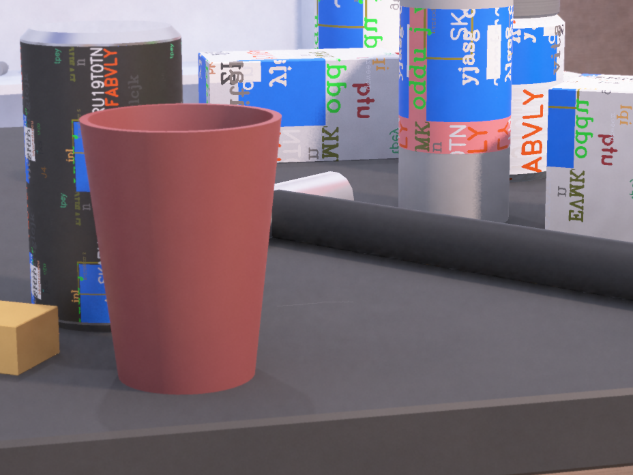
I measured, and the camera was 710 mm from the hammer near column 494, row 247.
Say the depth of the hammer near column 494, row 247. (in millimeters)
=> 710 mm
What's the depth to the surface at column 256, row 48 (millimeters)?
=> about 2618 mm
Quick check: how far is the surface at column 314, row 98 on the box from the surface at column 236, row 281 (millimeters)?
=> about 474 mm
